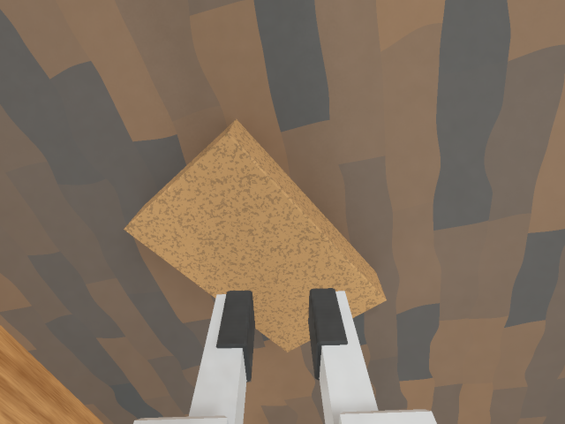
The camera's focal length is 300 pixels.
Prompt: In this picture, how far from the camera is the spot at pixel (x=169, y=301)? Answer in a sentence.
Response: Along the camera's viewing axis, the spot at pixel (x=169, y=301) is 22 centimeters out.

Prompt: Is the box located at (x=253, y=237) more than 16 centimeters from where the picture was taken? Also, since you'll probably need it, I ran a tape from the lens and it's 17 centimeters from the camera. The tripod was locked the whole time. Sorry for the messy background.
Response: yes

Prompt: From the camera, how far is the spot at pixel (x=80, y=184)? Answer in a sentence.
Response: The z-distance from the camera to the spot at pixel (x=80, y=184) is 19 centimeters.

